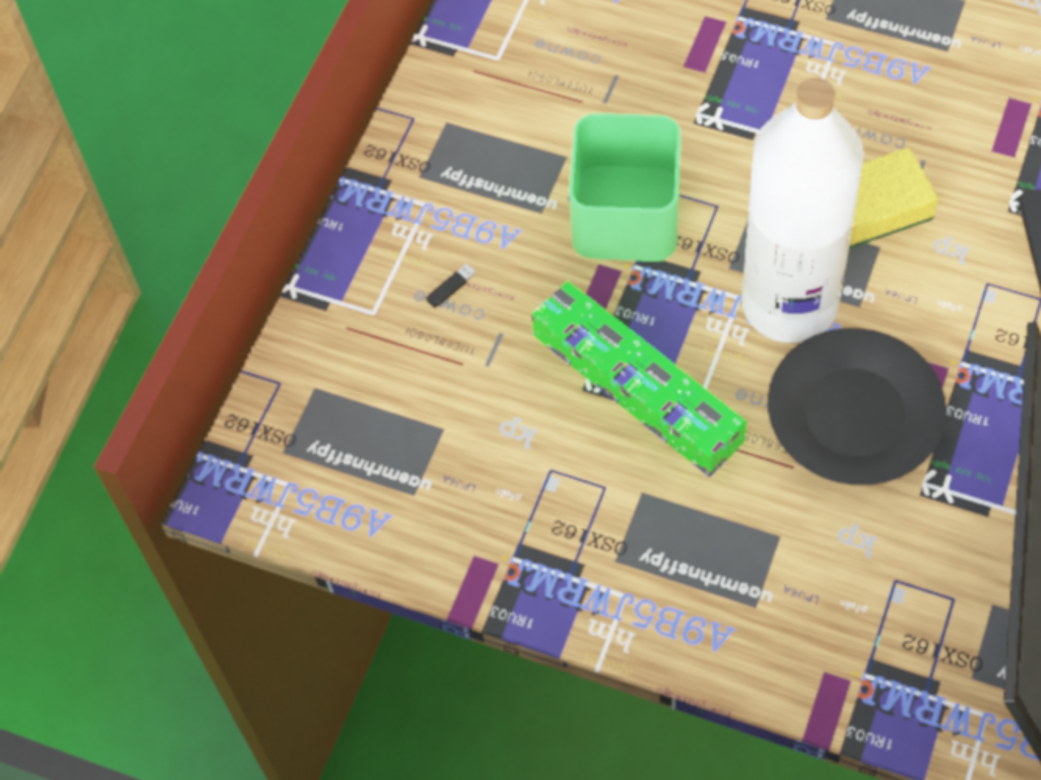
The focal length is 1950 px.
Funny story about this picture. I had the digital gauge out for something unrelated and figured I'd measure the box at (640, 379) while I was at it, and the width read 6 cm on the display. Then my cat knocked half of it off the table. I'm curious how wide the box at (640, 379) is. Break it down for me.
Physical size ≈ 6.0 cm (given)
There's nothing to calculate: the width is 6.0 cm.
